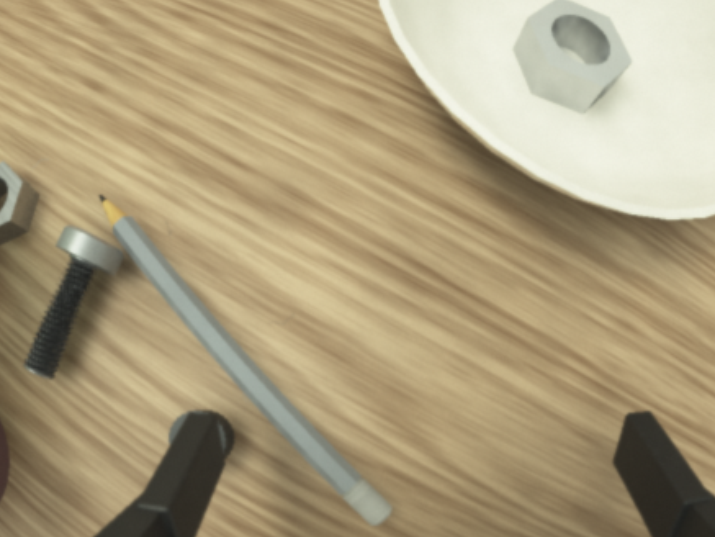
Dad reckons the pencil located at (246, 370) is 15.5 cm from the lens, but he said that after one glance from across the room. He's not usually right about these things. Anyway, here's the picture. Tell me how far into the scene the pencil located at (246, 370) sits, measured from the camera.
15.2 cm
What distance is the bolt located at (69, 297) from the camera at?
14.9 cm
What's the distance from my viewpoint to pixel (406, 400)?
16 cm
